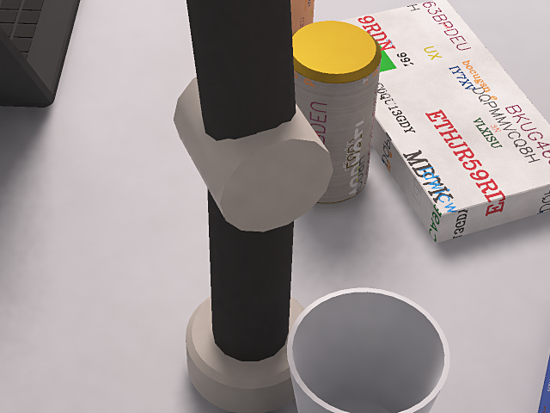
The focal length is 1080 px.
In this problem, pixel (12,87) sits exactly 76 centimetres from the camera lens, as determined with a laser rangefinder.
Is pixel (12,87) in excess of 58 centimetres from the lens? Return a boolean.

true

